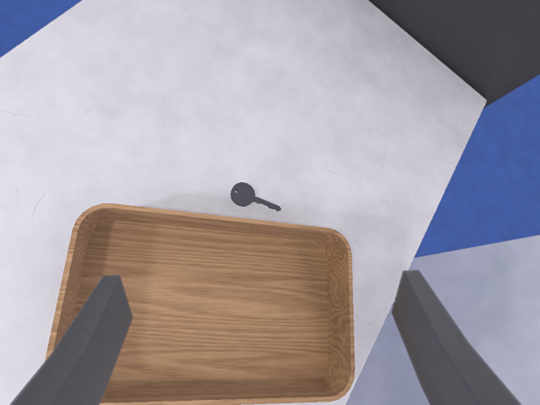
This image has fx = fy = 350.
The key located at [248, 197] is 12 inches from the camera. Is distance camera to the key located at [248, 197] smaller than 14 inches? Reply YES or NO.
YES.
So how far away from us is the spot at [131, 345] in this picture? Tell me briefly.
The depth is 10 inches.
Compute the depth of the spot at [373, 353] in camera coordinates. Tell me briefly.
It's 29 inches away.
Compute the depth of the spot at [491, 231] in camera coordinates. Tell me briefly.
It's 40 inches away.
